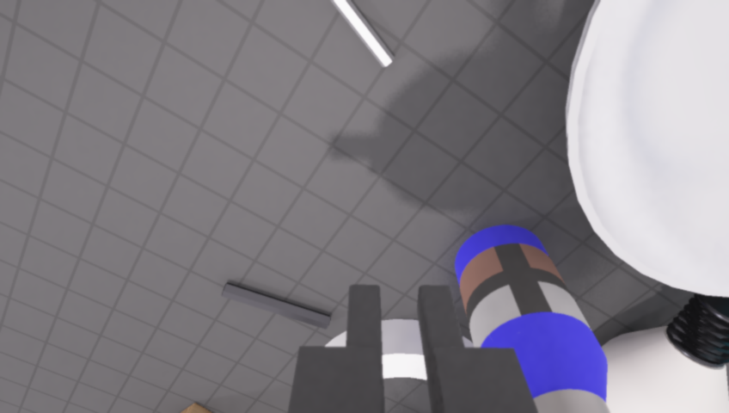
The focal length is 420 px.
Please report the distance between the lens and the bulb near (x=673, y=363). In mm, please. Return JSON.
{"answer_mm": 192}
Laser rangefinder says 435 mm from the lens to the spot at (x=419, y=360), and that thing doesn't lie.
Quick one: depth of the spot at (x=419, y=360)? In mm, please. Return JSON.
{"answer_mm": 435}
